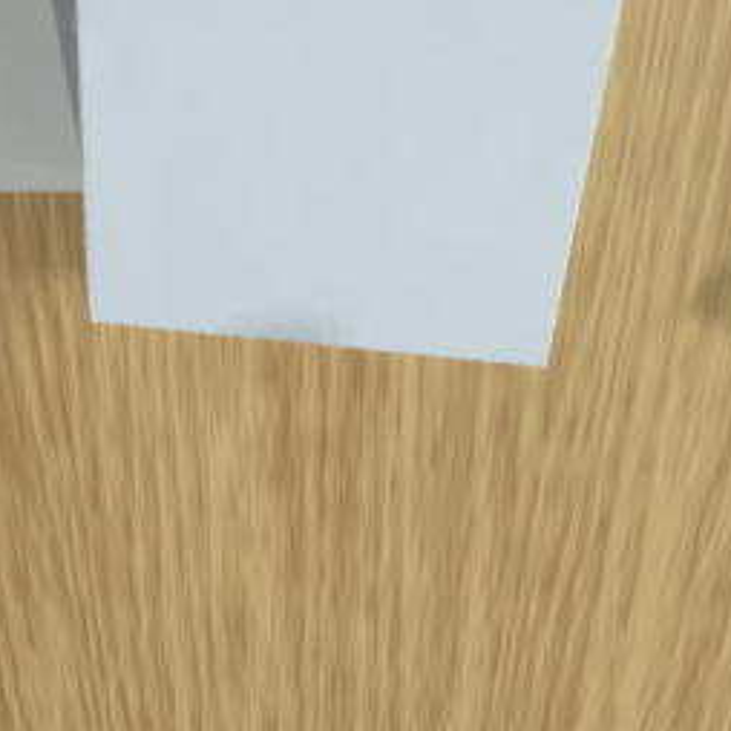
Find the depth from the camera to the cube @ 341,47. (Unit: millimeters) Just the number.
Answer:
149
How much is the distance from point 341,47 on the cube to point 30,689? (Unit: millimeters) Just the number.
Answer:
220
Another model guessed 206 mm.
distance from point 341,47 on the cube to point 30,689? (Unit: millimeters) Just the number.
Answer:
220
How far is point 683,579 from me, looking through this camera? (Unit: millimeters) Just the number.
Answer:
289
